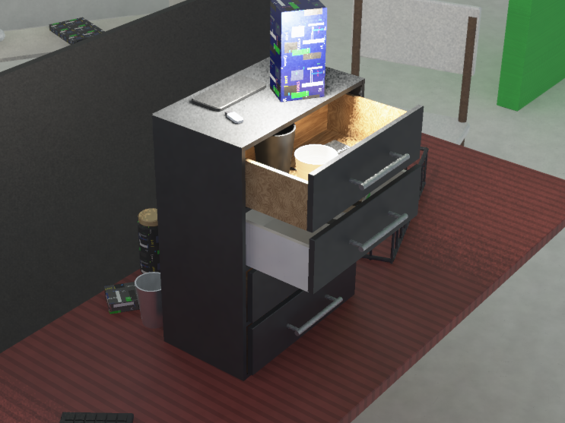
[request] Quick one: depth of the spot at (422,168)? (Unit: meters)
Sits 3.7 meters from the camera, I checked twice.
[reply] 3.7
